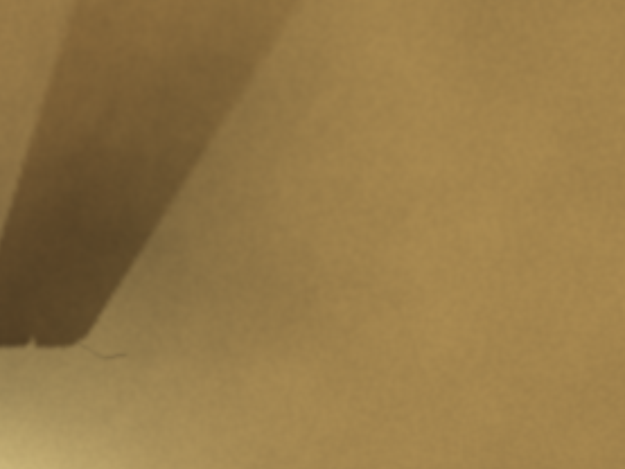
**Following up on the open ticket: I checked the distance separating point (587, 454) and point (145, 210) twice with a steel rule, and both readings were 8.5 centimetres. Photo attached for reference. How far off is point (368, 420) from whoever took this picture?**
14.7 centimetres

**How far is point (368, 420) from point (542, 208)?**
4.5 centimetres

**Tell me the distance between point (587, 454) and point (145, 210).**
8.5 centimetres

